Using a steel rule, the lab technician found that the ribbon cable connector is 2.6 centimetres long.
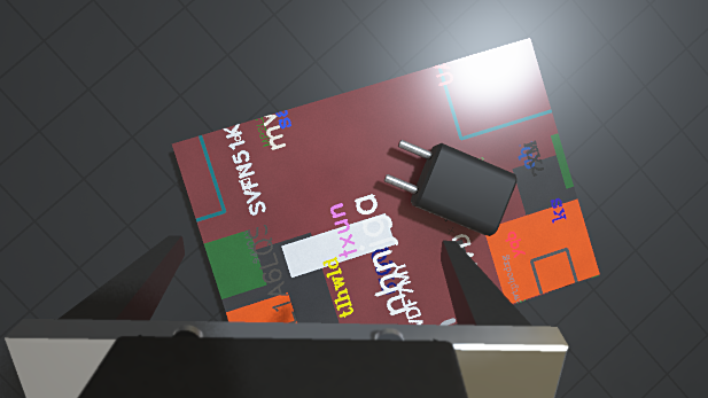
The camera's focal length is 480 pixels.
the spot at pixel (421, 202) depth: 23.4 centimetres
